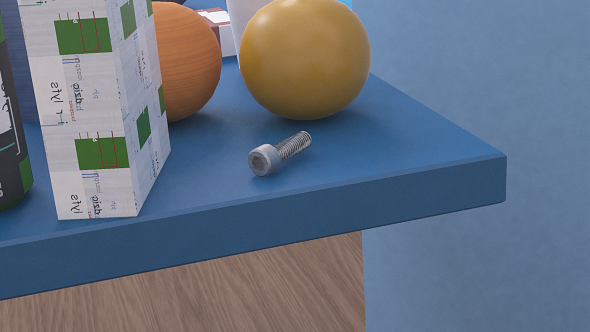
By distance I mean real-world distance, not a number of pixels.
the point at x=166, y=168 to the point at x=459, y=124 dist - 0.52 m
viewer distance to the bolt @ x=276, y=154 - 0.43 m
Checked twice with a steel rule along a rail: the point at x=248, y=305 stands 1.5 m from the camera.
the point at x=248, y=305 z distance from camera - 1.5 m
